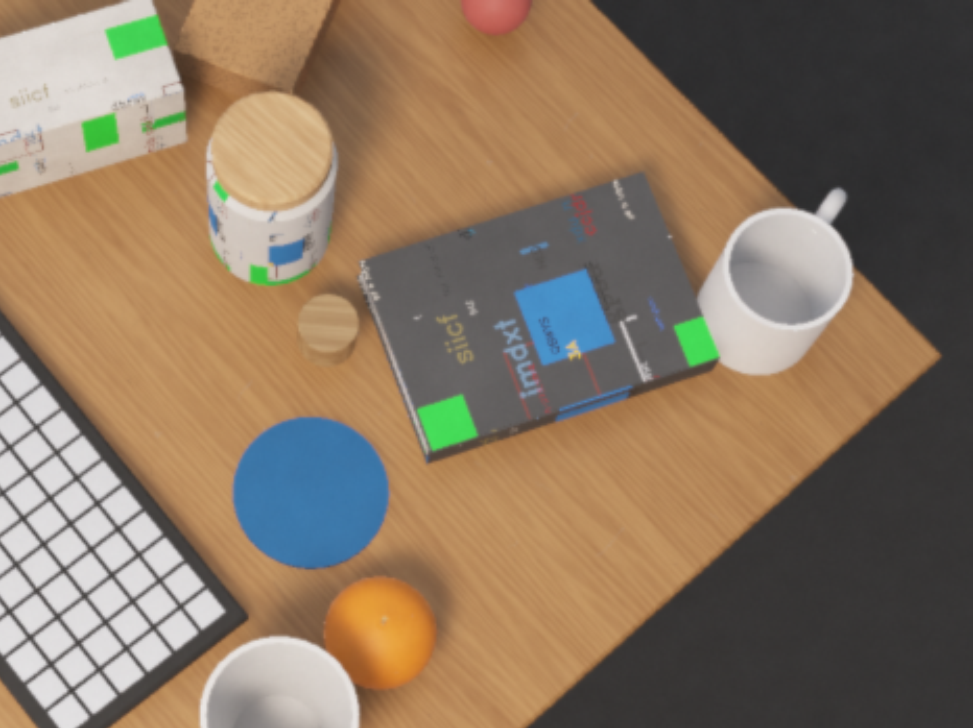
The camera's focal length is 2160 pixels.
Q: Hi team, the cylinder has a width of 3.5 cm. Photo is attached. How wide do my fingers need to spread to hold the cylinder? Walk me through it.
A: Real size = 3.5 cm (as stated)
Answer: 3.5 cm
